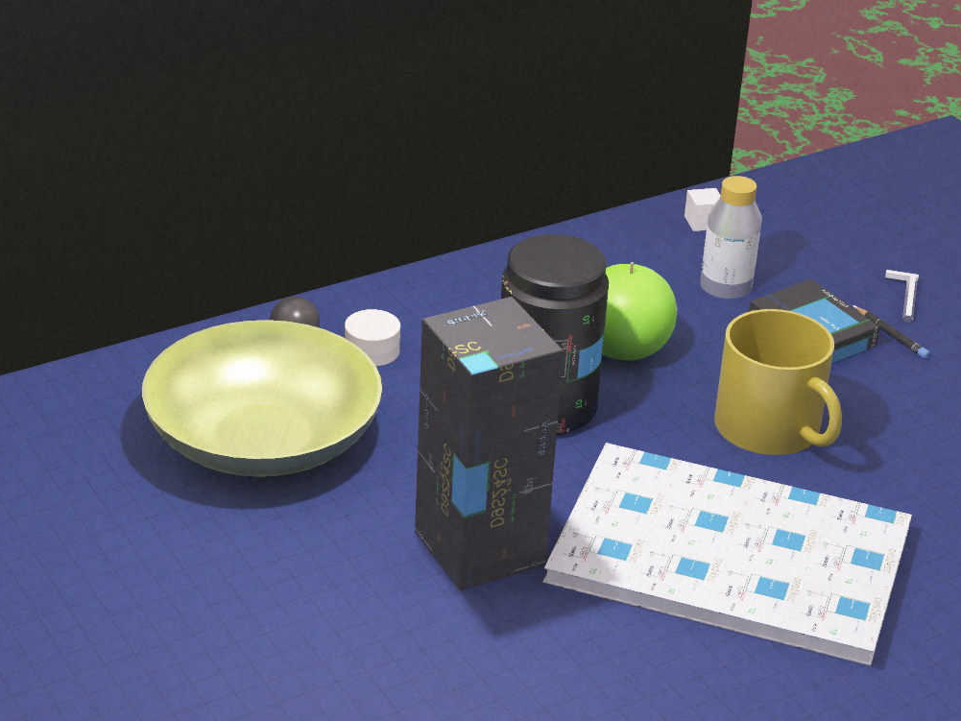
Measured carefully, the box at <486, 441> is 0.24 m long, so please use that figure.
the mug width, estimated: 0.1 m
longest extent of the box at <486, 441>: 0.24 m
